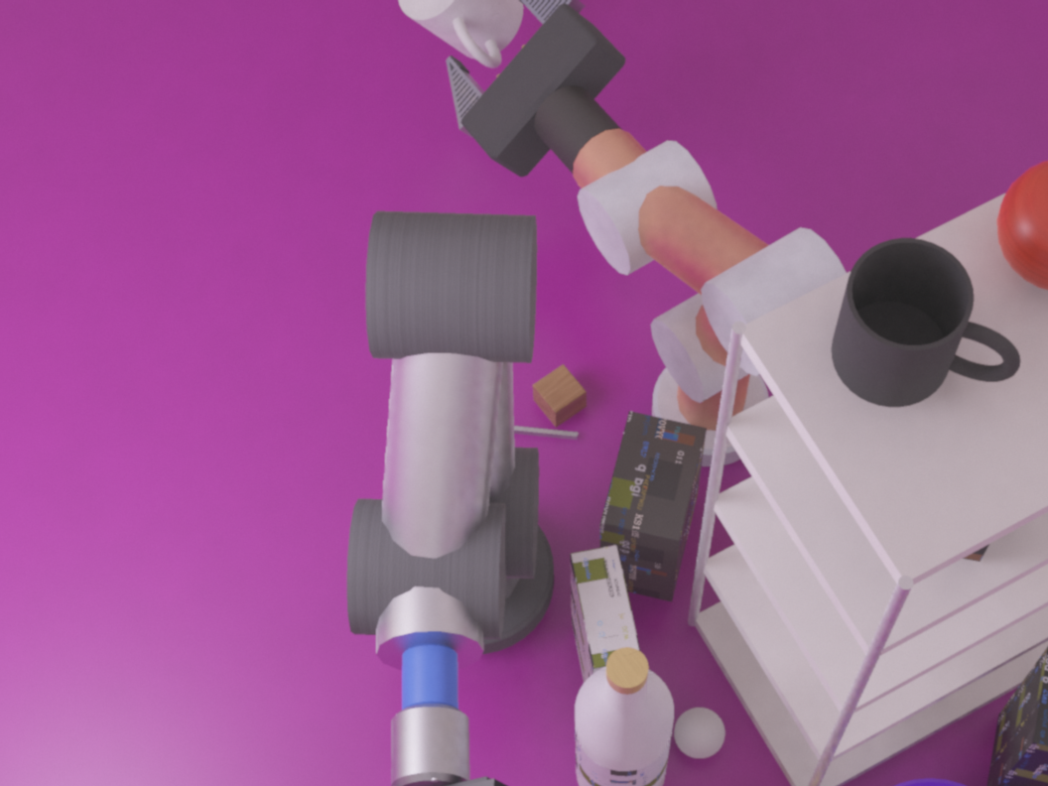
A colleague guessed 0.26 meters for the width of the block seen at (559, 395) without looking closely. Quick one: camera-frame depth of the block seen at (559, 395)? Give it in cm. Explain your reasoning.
Actual size ~ 4.1 cm
Edges: (540, 408), (578, 382)
Size in the image = sqrt((578 - 540)**2 + (408 - 382)**2) = 46 px
Focal length ~ 1950 px
Depth = focal length * actual size / size in the image = 1950 * 4.1 / 46 = 173.8 cm
